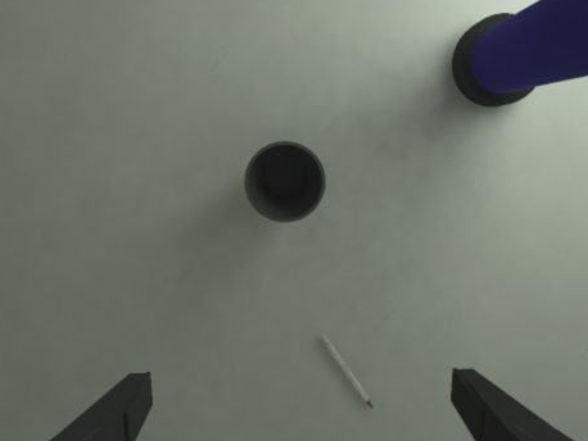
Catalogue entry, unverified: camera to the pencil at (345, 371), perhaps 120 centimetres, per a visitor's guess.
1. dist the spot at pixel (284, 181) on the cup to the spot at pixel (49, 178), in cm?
25 centimetres
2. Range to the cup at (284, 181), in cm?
48 centimetres
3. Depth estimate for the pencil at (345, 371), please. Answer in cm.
51 centimetres
